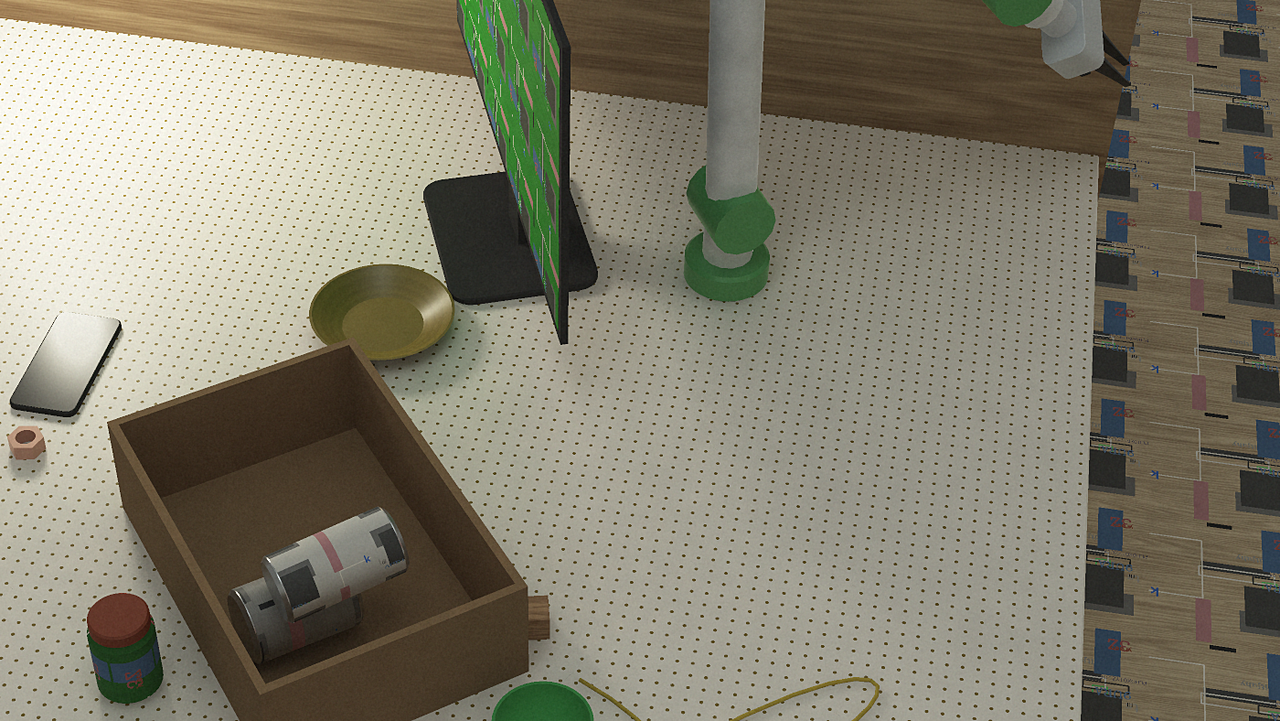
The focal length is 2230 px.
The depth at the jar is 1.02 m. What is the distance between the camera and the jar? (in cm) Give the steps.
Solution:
Distance from the camera ~ 102.0 cm (from the question)
No estimate is needed, so the answer is 102.0 cm.
